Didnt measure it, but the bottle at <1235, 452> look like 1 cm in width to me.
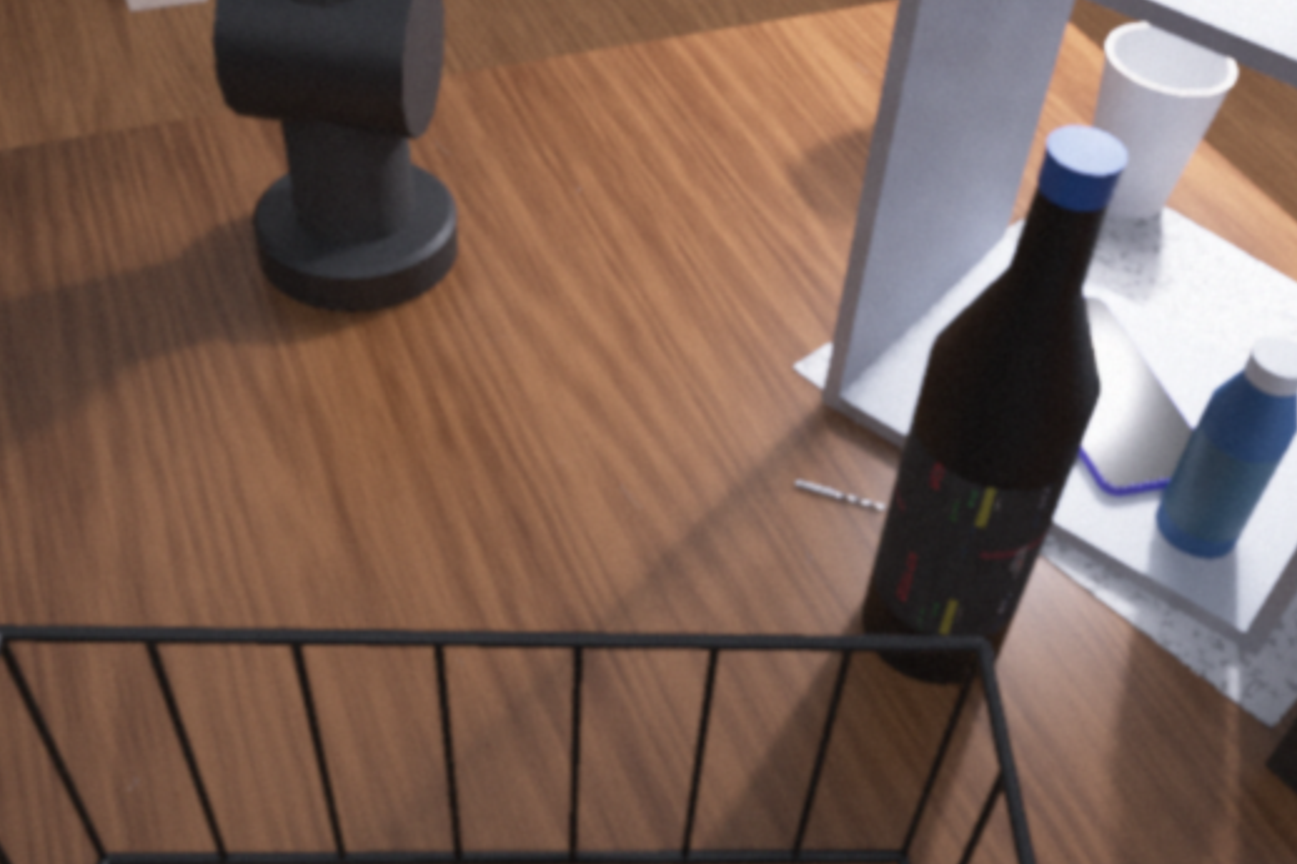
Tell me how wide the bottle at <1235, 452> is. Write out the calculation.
Distance ≈ 71.7 cm
Edges: (1195, 424), (1278, 466)
Size in pixels = sqrt((1278 - 1195)^2 + (466 - 424)^2) = 93 px
Focal length ≈ 1400 px
True size = distance * size in pixels / focal length = 71.7 * 93 / 1400 = 4.8 cm
